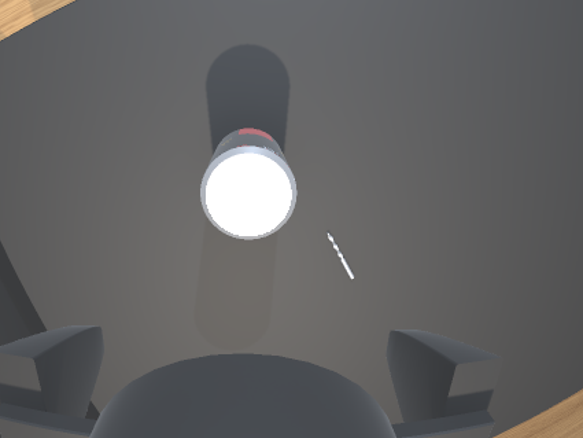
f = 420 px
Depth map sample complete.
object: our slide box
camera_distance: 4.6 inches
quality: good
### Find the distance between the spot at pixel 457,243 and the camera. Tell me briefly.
Around 18 inches.

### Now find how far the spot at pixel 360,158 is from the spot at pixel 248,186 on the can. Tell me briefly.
Approximately 6 inches.

